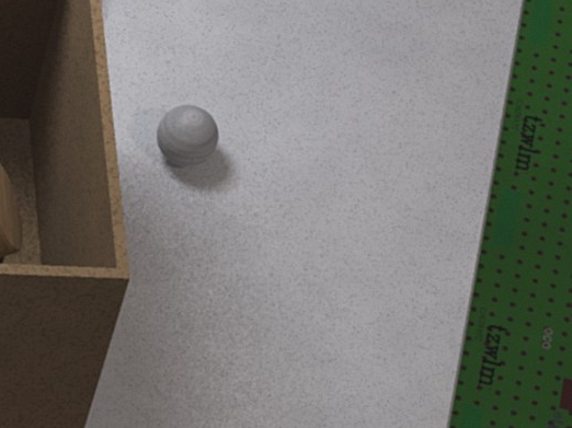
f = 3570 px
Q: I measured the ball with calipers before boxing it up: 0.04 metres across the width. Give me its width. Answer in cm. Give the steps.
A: Real span ≈ 4.0 cm, as given
Answer: 4.0 cm
